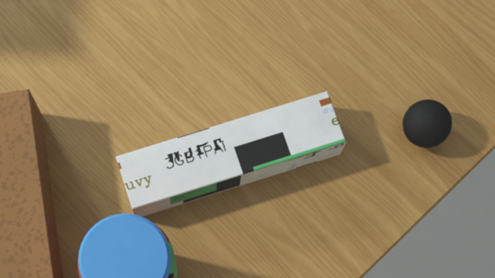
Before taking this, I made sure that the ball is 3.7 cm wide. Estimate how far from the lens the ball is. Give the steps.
True size = 3.7 cm (your figure)
Opposite edges: (409, 141), (444, 106)
Apparent size = sqrt((444 - 409)**2 + (141 - 106)**2) = 49 px
Focal length ~ 980 px
Distance from the camera = focal length * true size / apparent size = 980 * 3.7 / 49 = 74.0 cm
